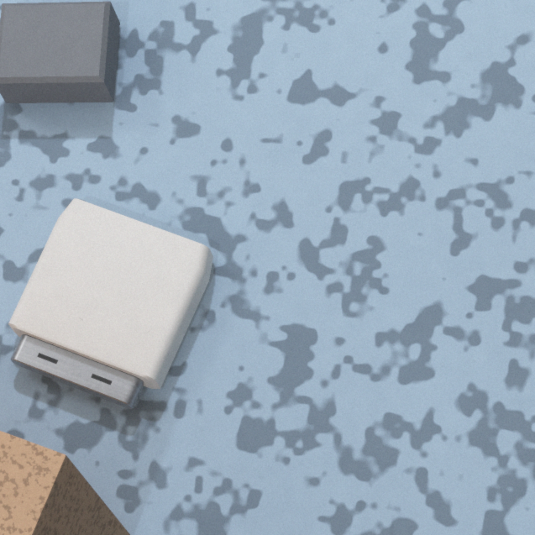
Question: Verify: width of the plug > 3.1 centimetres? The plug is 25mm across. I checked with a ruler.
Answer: No

